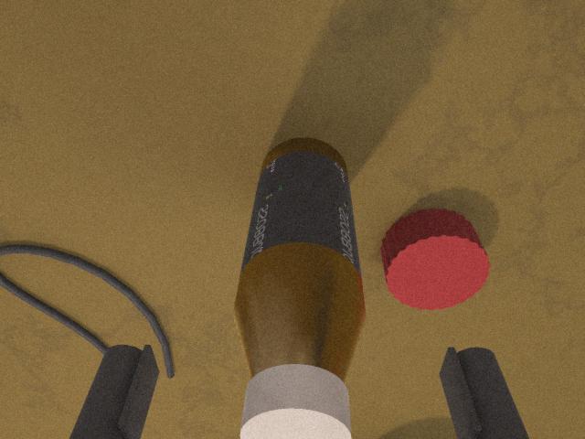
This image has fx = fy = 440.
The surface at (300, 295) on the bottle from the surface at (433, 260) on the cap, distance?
approximately 11.9 cm
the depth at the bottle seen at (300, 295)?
approximately 13.4 cm
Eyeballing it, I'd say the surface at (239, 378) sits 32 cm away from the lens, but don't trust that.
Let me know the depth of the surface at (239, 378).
approximately 33.6 cm
